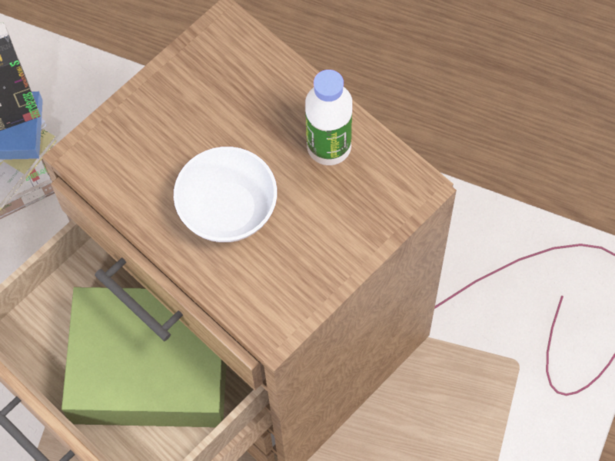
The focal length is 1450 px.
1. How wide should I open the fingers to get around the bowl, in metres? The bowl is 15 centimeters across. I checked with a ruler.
0.15 meters
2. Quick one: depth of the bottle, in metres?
2.07 meters
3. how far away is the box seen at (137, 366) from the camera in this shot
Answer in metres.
2.25 meters
